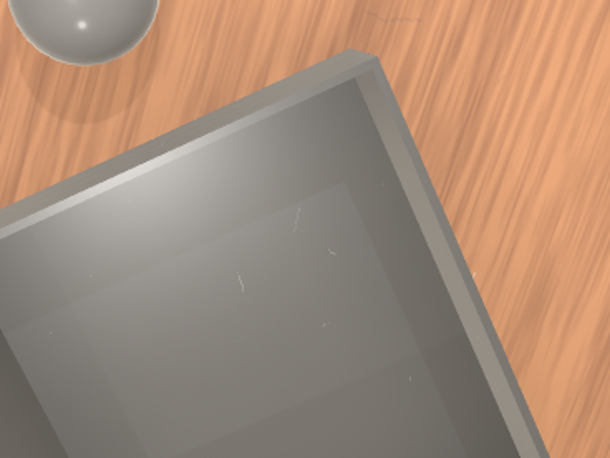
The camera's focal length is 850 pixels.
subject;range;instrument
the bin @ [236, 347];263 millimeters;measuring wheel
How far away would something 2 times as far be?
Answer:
526 millimeters
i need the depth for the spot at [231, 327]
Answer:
~261 millimeters
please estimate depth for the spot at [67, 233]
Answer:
~251 millimeters
